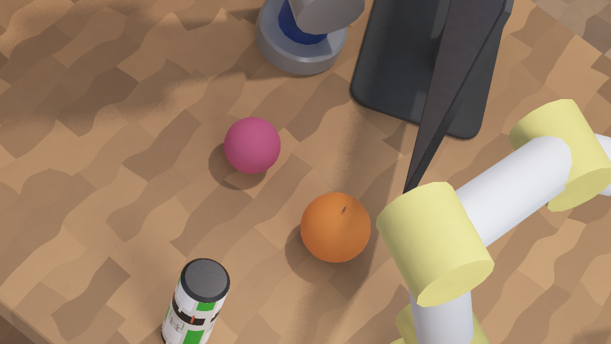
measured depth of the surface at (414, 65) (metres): 2.3
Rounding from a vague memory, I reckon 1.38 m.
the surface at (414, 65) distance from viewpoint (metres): 2.3
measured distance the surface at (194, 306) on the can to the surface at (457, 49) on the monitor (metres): 0.41
